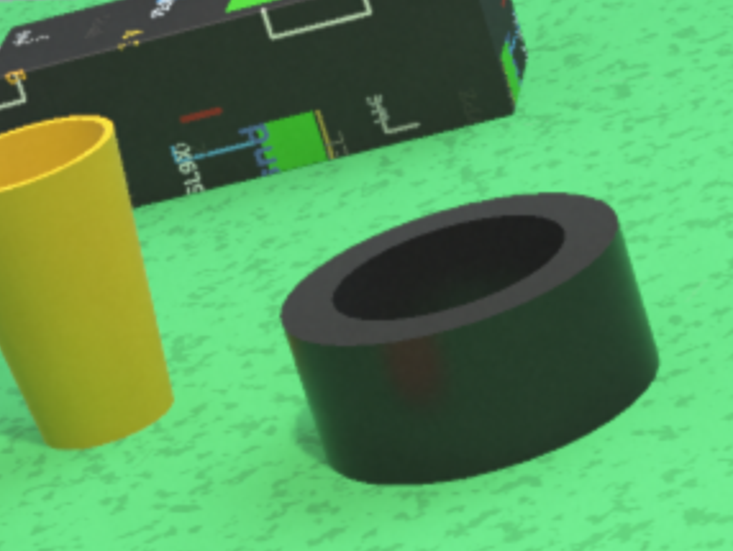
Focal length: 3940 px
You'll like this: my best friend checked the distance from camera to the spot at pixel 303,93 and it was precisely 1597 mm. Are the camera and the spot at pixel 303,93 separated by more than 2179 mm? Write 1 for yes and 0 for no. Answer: 0
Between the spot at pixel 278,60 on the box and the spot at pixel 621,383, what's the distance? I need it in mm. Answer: 366 mm.
